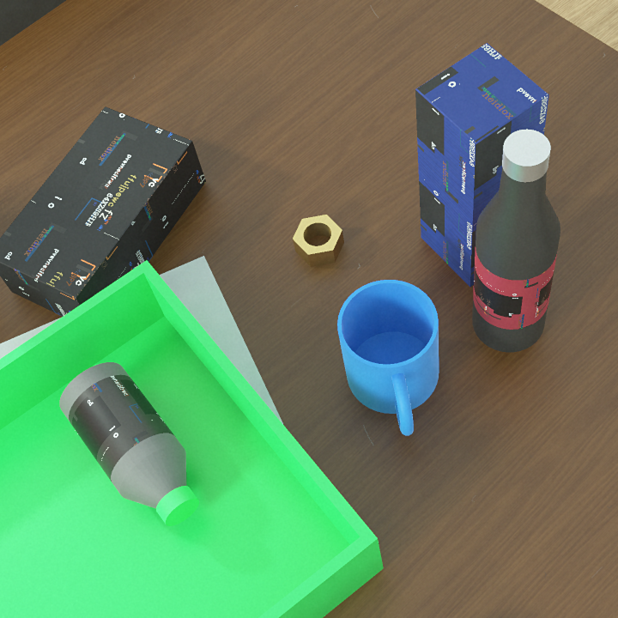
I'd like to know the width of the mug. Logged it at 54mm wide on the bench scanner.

54mm

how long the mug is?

It's 81mm long.

